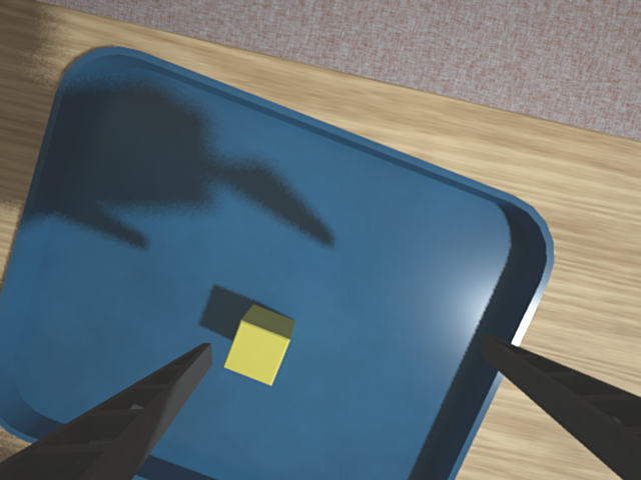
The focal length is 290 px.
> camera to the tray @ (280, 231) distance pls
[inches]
7.3
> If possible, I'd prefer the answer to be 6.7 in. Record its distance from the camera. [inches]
7.3
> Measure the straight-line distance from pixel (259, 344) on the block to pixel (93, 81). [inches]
7.4
